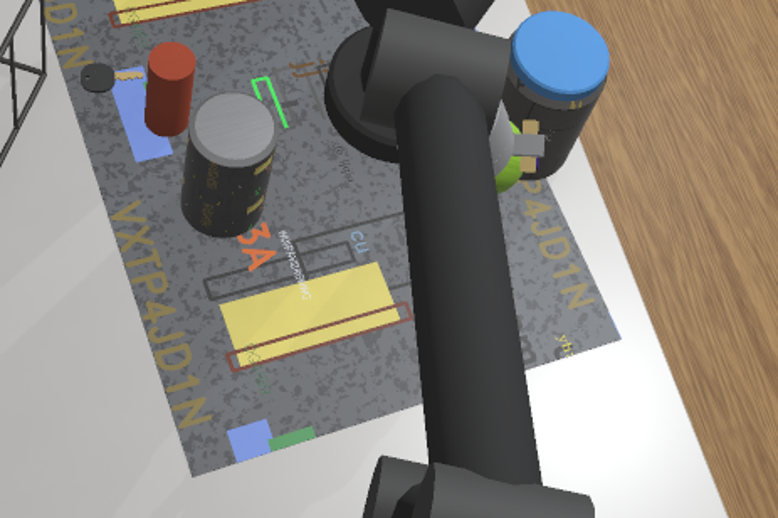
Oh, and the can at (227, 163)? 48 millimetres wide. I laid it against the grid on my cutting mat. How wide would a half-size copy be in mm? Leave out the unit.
24
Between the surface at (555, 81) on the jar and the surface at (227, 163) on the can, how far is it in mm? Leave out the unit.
200
